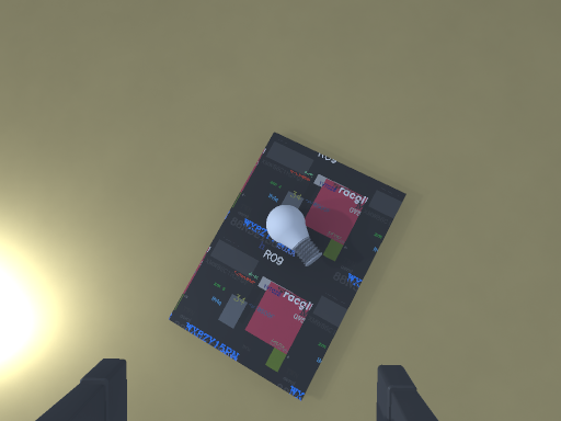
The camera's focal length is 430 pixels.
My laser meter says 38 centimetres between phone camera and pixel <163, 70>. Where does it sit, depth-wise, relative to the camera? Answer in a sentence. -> The camera is 38 centimetres from pixel <163, 70>.
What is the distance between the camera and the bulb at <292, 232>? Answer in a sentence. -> The depth is 30.1 centimetres.
